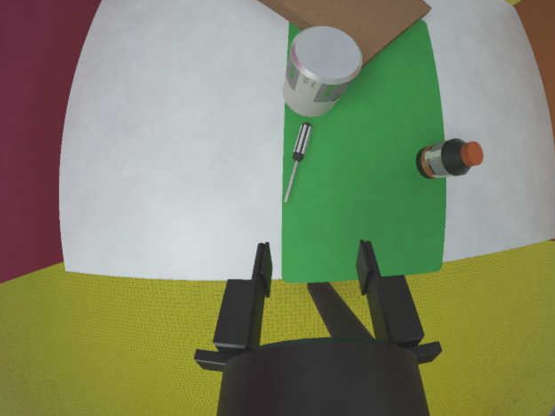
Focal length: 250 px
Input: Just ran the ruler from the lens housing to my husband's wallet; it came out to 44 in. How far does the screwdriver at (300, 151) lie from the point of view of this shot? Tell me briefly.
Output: The depth is 12.1 in.
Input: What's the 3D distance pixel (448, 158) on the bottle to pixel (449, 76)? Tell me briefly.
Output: They're about 8.3 in apart.
